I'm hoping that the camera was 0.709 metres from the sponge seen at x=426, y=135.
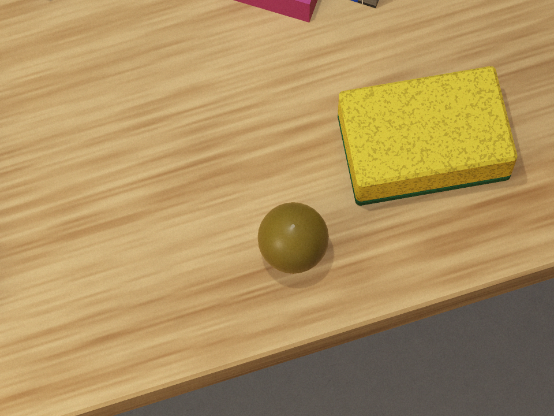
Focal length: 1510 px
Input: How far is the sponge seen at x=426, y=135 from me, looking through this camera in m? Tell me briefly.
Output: Roughly 0.849 m.
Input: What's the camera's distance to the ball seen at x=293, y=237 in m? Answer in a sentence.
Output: The ball seen at x=293, y=237 sits about 0.823 m away.
